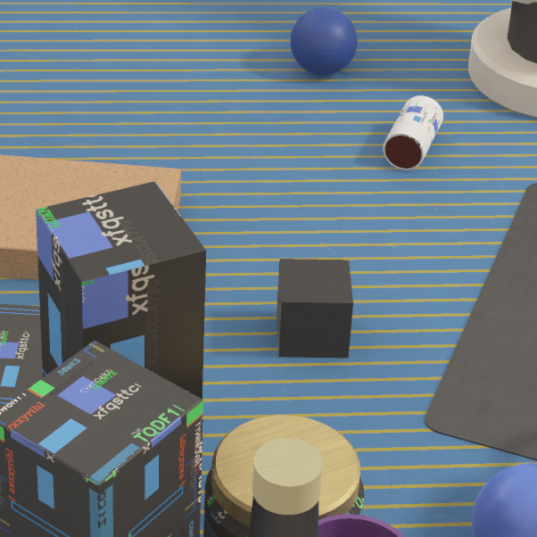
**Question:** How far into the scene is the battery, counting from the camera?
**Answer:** About 1.333 m.

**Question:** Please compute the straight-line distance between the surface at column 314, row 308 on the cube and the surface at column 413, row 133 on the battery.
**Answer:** Around 0.247 m, point to point.

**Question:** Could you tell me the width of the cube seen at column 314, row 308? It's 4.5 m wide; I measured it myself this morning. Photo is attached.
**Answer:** I think there's been a mix-up: it looks like 0.05 m, not 4.5 m.

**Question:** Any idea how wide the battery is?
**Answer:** I'd estimate 0.032 m.

